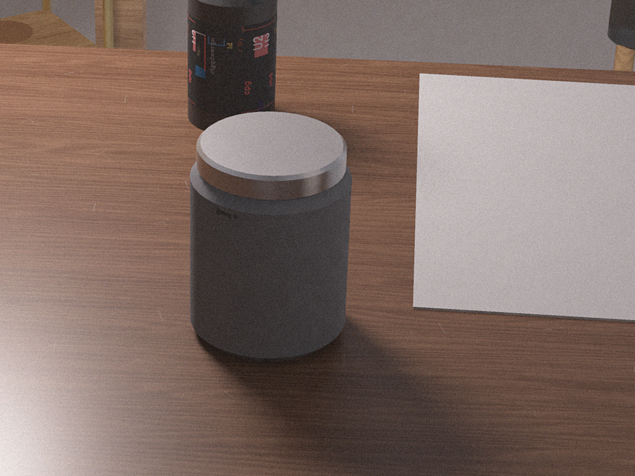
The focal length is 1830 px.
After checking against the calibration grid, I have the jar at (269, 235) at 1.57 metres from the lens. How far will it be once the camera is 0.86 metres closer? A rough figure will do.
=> 0.71 metres
